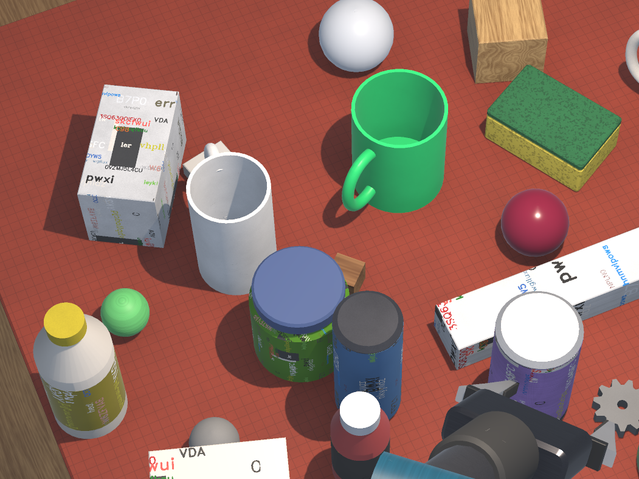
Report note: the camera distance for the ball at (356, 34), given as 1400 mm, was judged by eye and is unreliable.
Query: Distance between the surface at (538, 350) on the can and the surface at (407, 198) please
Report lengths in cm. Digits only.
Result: 24
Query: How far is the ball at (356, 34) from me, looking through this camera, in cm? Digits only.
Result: 152
